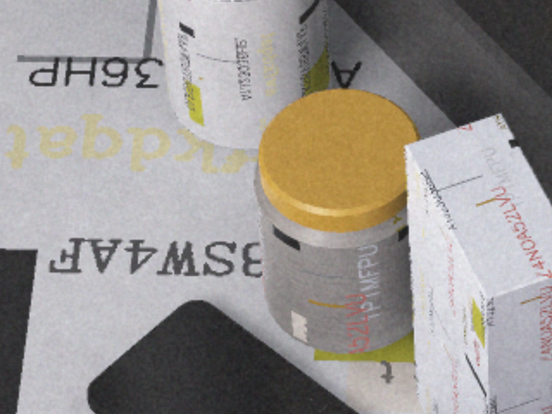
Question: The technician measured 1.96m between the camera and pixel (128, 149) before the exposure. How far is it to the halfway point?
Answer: 0.98m

